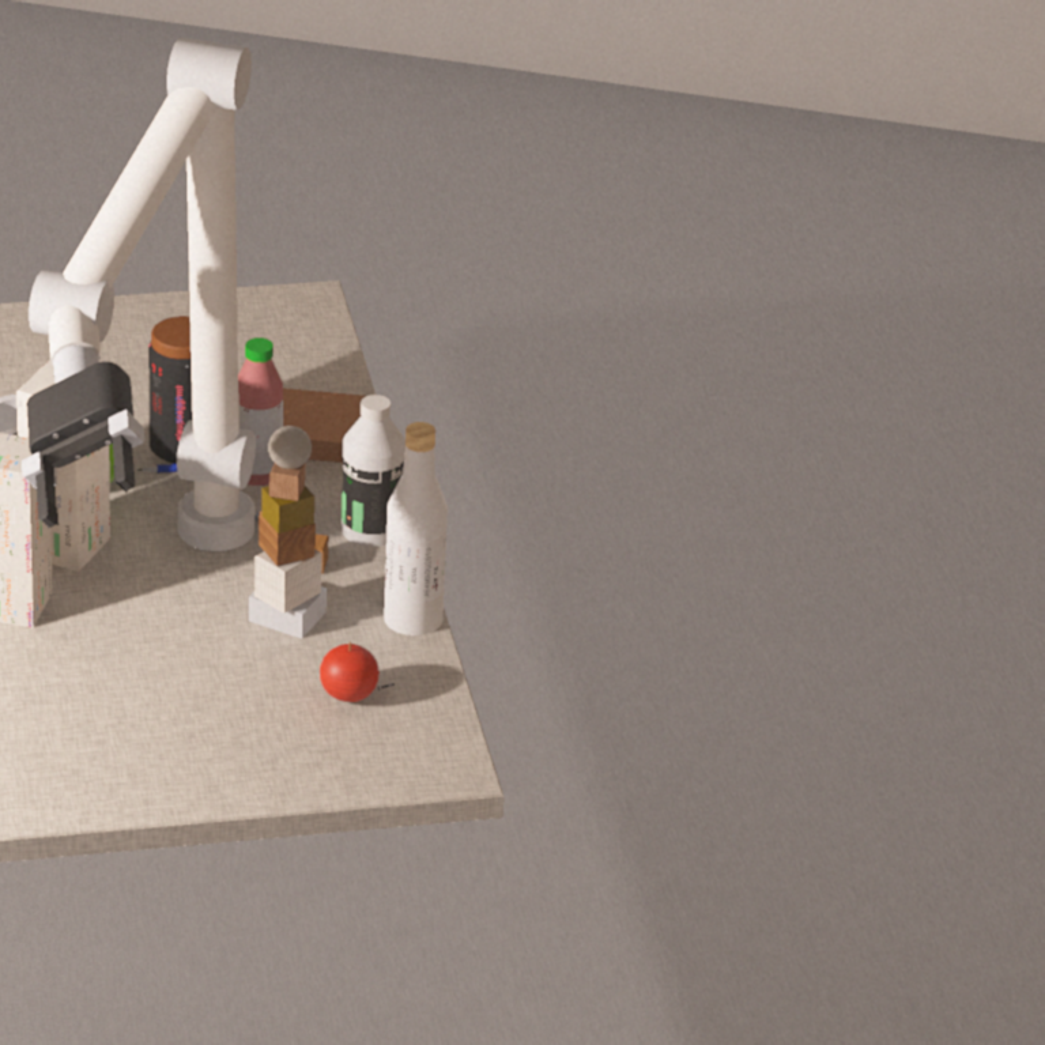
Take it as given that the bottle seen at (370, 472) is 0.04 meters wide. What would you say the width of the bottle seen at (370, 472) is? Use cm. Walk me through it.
Real size ~ 4.0 cm, as given
Answer: 4.0 cm
